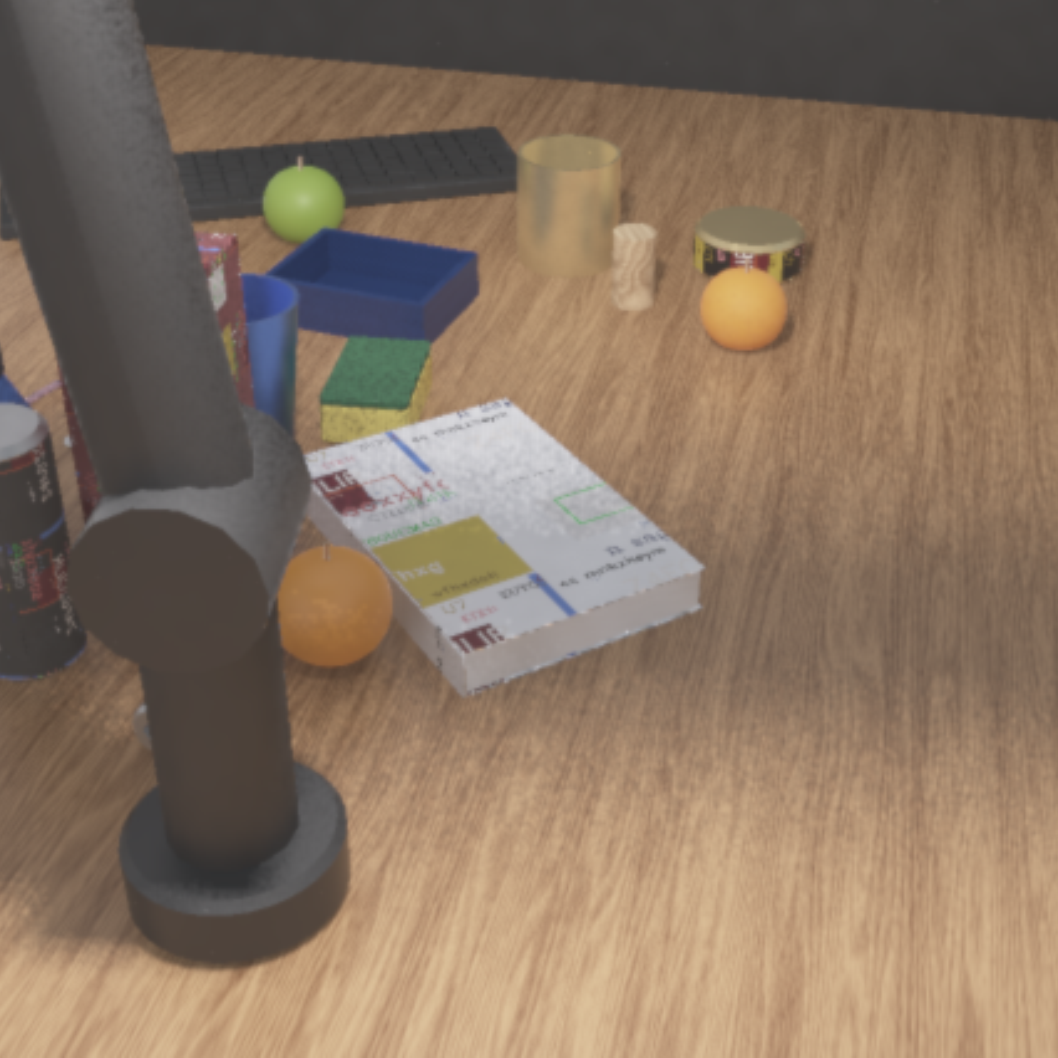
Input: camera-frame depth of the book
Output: 86.1 cm
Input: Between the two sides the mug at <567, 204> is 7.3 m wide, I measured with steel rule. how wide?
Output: I think there's been a mix-up: it looks like 7.3 cm, not 7.3 m.
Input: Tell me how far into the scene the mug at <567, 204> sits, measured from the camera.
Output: 118.6 cm
